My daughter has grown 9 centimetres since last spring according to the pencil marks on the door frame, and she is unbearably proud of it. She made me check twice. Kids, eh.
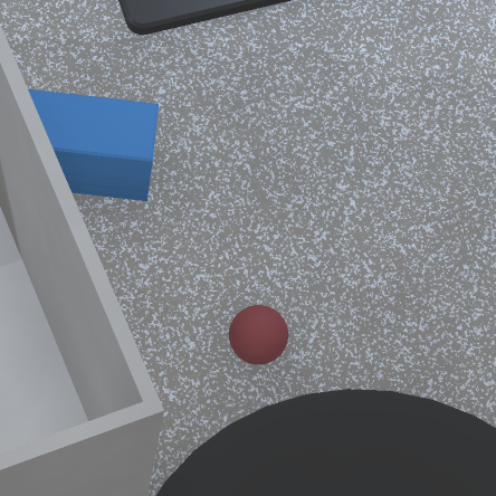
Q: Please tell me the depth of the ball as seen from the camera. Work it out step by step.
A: Real span ~ 3.1 cm
Edge pixels: (229, 335), (287, 335)
Span in the image = 287 - 229 = 58 px
Focal length ~ 2370 px
Distance = focal length * real span / span in the image = 2370 * 3.1 / 58 = 126.7 cm
